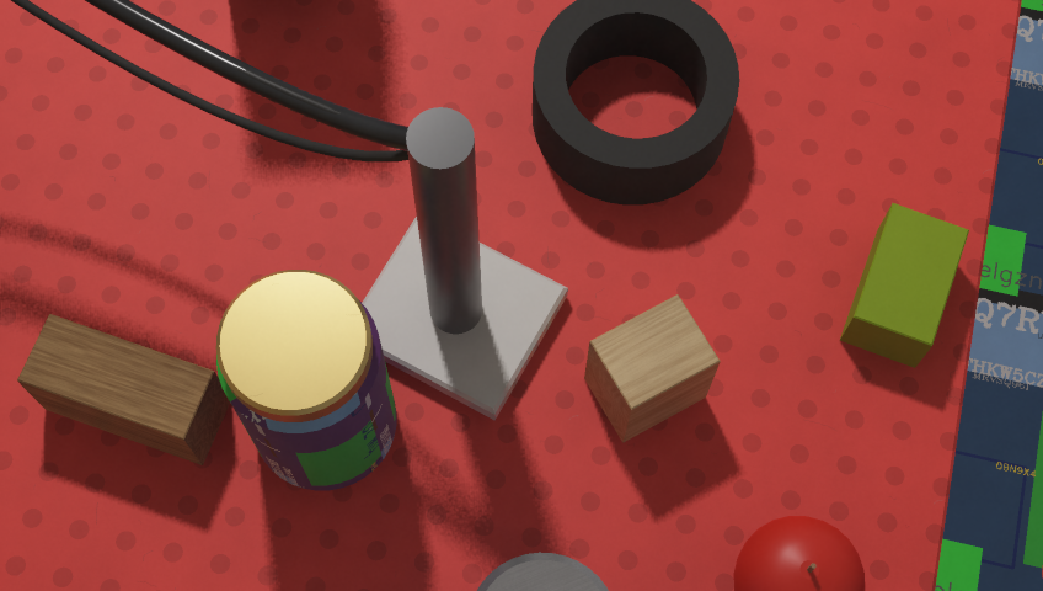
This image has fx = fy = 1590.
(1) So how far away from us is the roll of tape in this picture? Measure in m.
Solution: ~0.886 m
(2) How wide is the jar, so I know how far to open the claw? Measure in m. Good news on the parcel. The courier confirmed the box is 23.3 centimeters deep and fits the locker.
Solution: ~0.072 m
